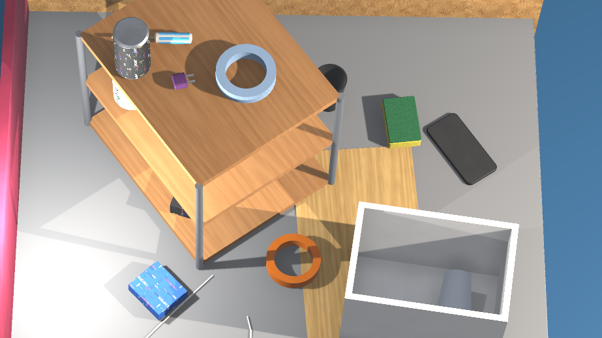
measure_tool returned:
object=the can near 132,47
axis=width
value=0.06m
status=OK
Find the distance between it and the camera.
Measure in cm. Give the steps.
Physical size ≈ 6.0 cm (your figure)
Edges: (114, 48), (149, 47)
Apparent size = √((149 - 114)² + (48 - 47)²) = 35 px
Focal length ≈ 2330 px
Depth = focal length · physical size / apparent size = 2330 · 6.0 / 35 = 399.4 cm
